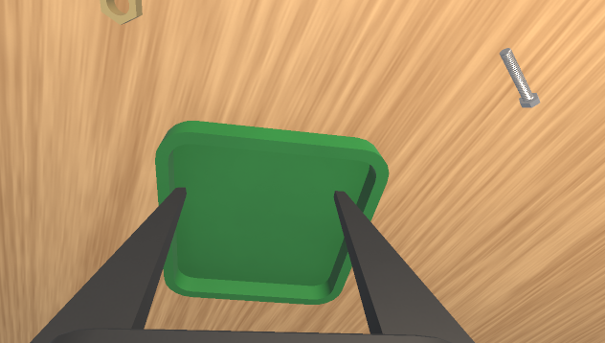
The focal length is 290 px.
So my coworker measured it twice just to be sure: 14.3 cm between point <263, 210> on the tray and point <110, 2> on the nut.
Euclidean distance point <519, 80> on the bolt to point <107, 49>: 21 cm
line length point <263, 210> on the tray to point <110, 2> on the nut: 14.3 cm
